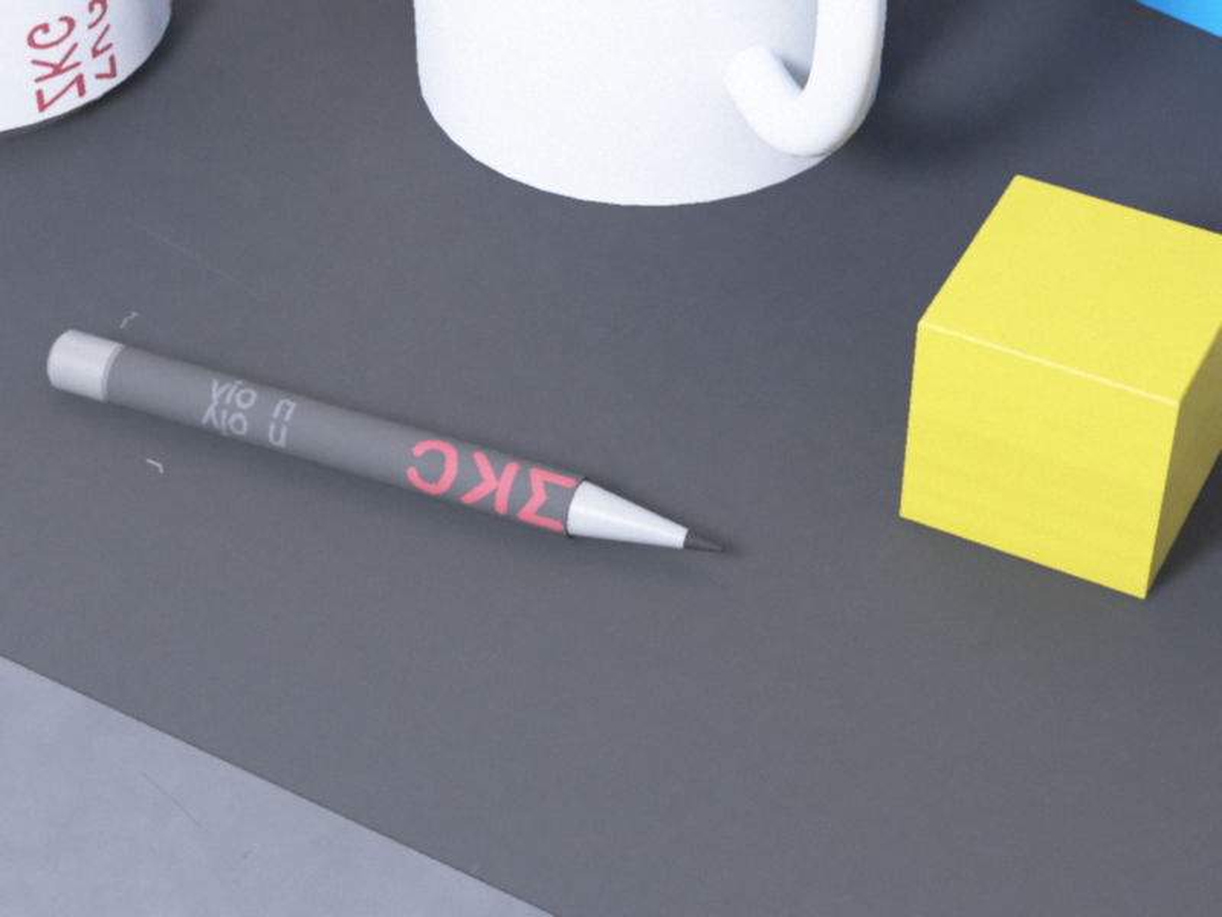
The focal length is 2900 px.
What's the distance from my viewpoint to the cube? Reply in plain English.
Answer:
Close to 402 millimeters.
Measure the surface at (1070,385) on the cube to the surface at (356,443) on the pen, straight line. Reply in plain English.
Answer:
My estimate is 107 millimeters.
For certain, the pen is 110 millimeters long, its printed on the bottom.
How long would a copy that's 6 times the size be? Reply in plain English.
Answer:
That would be 660 millimeters.
